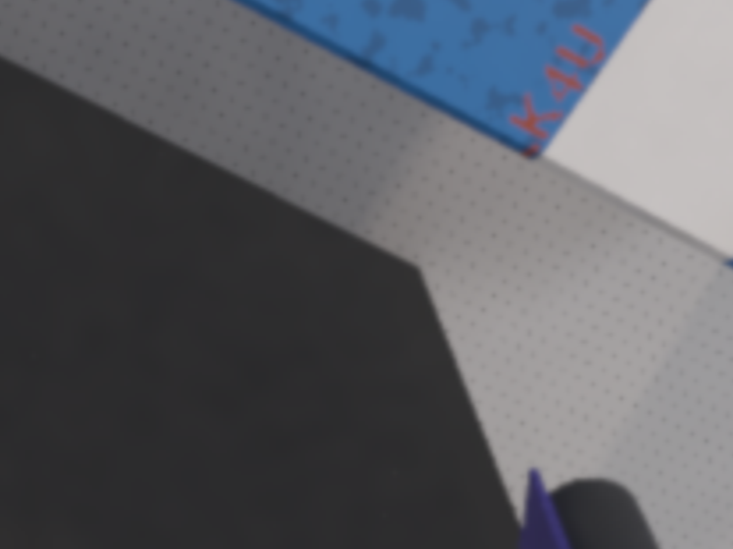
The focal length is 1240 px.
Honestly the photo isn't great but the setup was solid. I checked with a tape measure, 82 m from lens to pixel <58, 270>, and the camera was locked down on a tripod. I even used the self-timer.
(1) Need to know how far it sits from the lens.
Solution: I think there's been a mix-up: it looks like 82.5 cm, not 82 m.
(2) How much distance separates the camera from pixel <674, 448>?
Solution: 139.6 cm.
